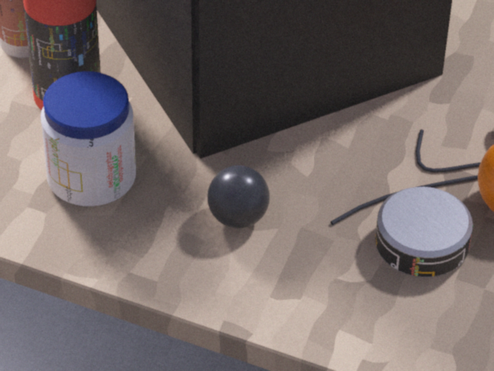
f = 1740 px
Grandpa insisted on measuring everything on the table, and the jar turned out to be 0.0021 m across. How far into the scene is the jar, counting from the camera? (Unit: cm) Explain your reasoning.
0.0021 m can't be right, so I'll go by the picture.
True size ≈ 8.2 cm
Opposite edges: (43, 143), (134, 134)
Size in pixels = √((134 - 43)² + (143 - 134)²) = 91 px
Depth = focal length × true size / size in pixels = 1740 × 8.2 / 91 = 156.8 cm
